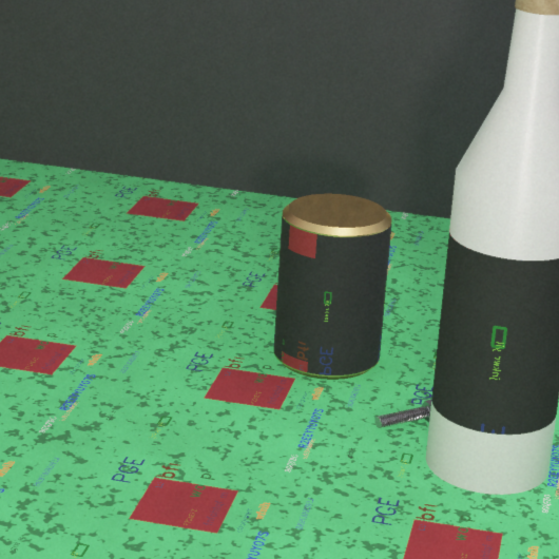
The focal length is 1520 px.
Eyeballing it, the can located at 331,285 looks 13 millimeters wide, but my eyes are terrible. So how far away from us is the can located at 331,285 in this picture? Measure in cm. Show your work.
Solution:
Physical span ≈ 7.2 cm
Edges: (278, 282), (385, 290)
Apparent span = sqrt((385 - 278)^2 + (290 - 282)^2) = 107 px
Distance from the camera = focal length * physical span / apparent span = 1520 * 7.2 / 107 = 102.3 cm
